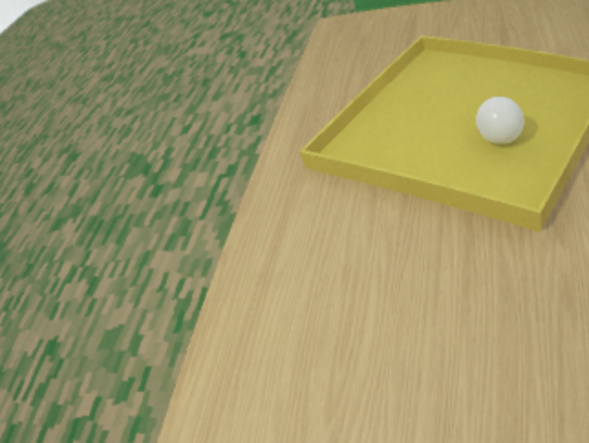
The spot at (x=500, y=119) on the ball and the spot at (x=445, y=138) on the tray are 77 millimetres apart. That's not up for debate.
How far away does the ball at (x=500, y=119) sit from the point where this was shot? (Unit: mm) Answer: 529 millimetres.
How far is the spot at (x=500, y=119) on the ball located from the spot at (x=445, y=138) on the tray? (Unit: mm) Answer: 77 millimetres.
